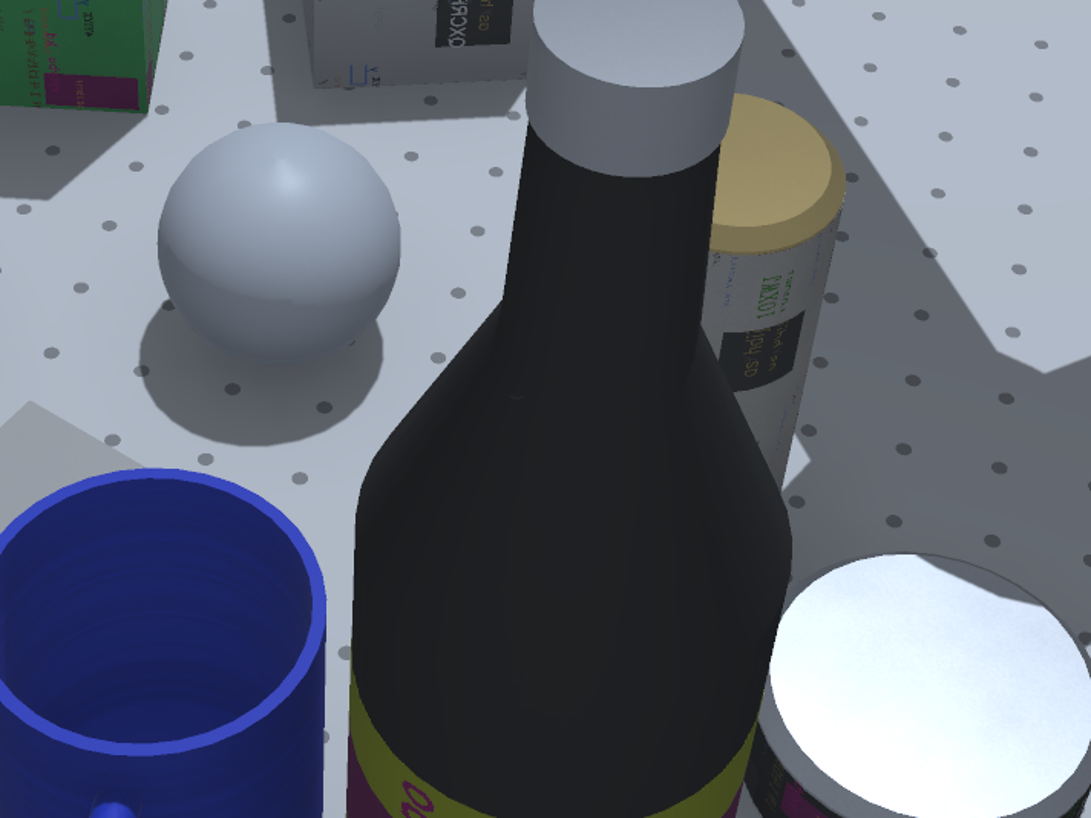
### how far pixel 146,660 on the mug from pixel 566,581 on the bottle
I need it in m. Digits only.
0.234

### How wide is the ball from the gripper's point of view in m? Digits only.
0.065

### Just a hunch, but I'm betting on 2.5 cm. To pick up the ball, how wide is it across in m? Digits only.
0.065

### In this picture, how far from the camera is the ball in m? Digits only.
0.675

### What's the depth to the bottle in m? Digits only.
0.413

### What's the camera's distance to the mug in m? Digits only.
0.625

